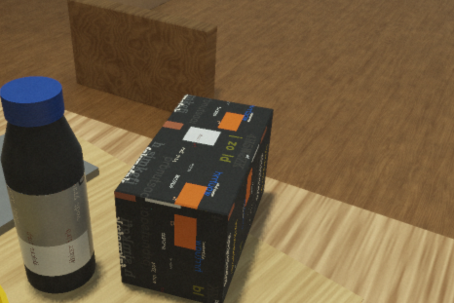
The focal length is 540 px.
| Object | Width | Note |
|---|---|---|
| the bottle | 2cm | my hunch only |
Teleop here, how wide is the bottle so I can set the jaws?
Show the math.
Depth: about 29.2 cm
Endpoints: (7, 189), (85, 179)
Size in pixels = sqrt((85 - 7)^2 + (189 - 179)^2) = 79 px
Physical size = depth * size in pixels / focal length = 29.2 * 79 / 540 = 4.3 cm
